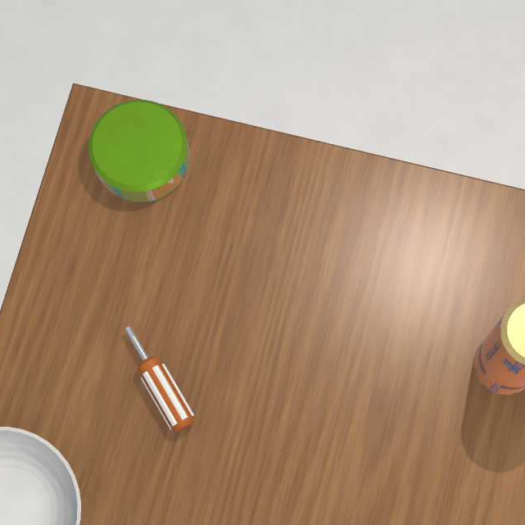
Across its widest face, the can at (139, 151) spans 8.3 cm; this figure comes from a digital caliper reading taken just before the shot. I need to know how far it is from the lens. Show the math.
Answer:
True size = 8.3 cm (as stated)
Edges: (92, 162), (185, 139)
Size in the image = √((185 − 92)² + (162 − 139)²) = 96 px
Focal length ≈ 1100 px
Distance from the camera = focal length × true size ÷ size in the image = 1100 × 8.3 ÷ 96 = 95.1 cm
